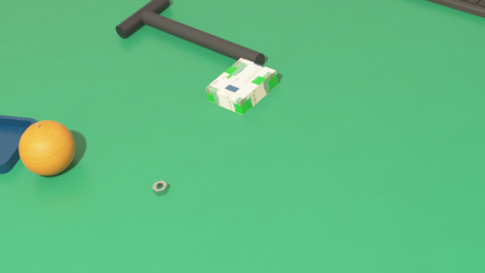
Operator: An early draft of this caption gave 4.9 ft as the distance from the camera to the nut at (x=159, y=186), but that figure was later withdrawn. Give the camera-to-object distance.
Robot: 4.8 ft
